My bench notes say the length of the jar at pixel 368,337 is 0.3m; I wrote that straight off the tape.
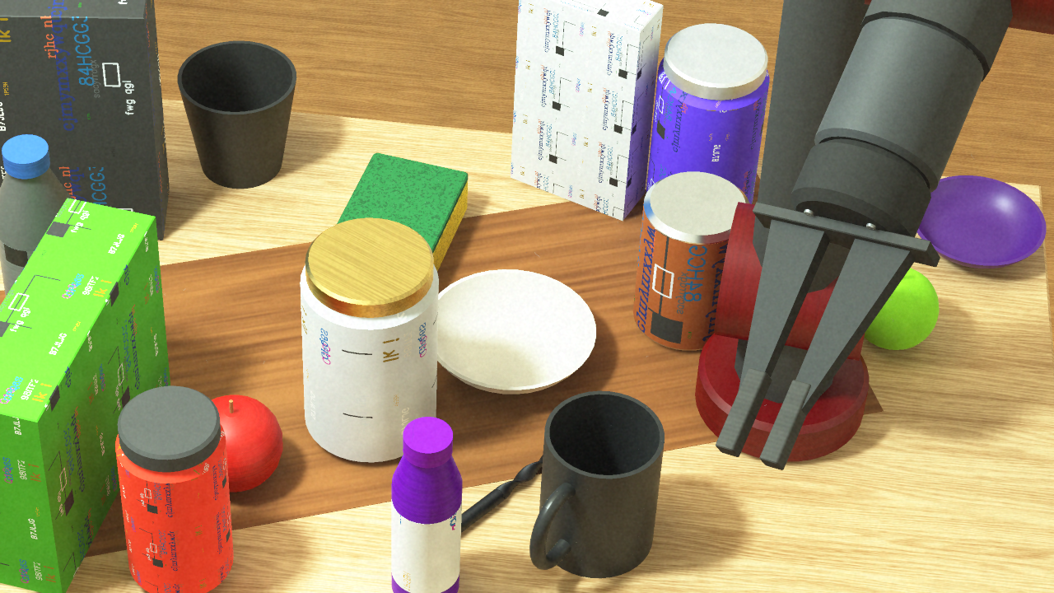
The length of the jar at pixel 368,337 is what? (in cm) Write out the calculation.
Physical size = 30.0 cm, as given
There's nothing to calculate: the length is 30.0 cm.
